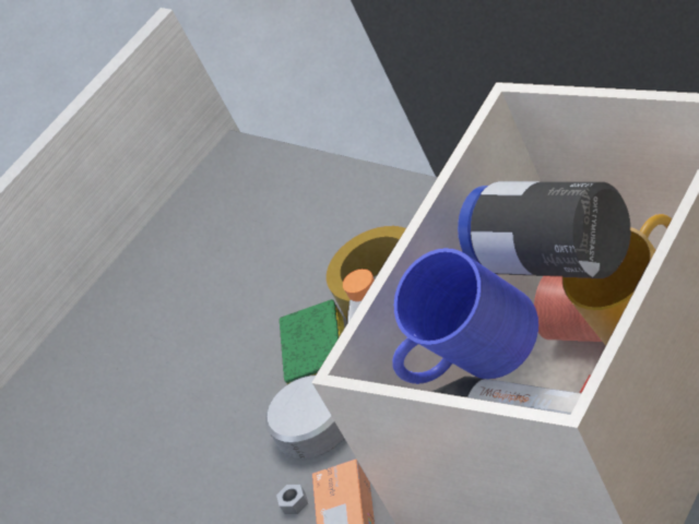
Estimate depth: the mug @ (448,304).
~1.72 metres.
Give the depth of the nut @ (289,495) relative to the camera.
~1.91 metres.
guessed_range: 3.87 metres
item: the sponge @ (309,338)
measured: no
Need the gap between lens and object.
~2.02 metres.
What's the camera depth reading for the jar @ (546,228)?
~1.69 metres.
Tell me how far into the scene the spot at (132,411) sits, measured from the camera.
~2.09 metres.
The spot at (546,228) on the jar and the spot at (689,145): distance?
~0.19 metres.
